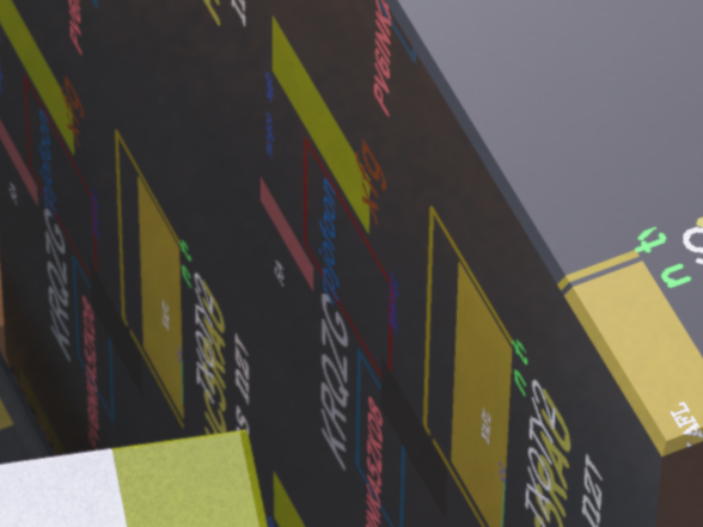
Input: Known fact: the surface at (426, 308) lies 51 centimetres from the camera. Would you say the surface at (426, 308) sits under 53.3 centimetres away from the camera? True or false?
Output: true
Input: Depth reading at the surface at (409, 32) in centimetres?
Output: 48.7 centimetres
